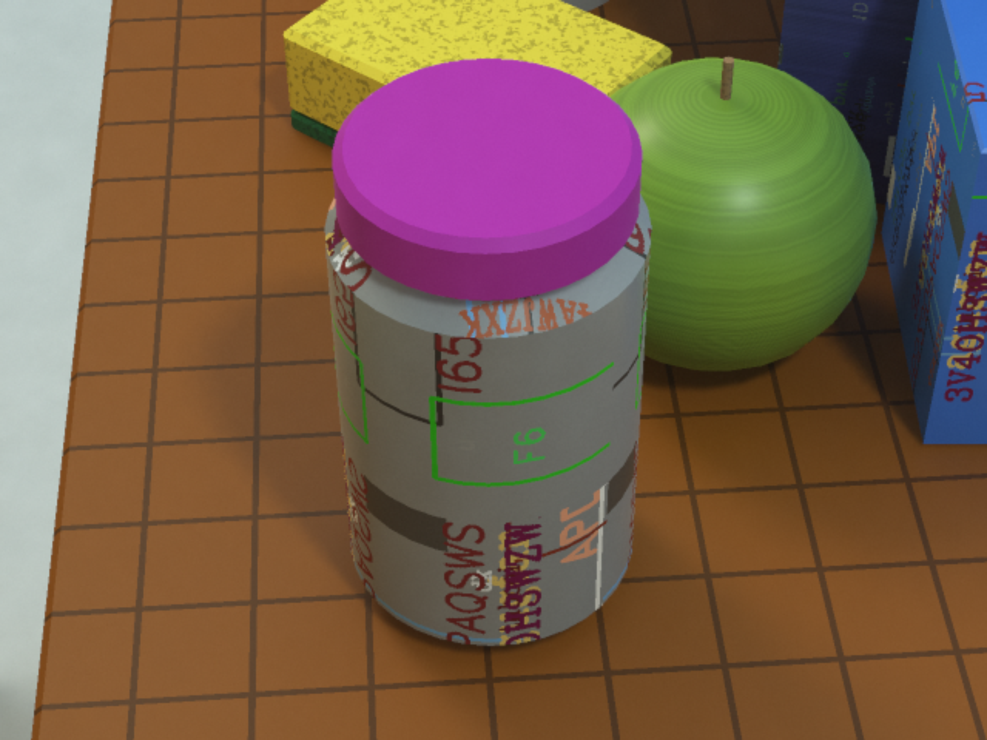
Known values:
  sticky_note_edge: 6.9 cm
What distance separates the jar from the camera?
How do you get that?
Physical size ≈ 6.0 cm
Endpoints: (335, 352), (643, 352)
Size in pixels = 643 - 335 = 308 px
Focal length ≈ 2070 px
Depth = focal length * physical size / size in pixels = 2070 * 6.0 / 308 = 40.3 cm
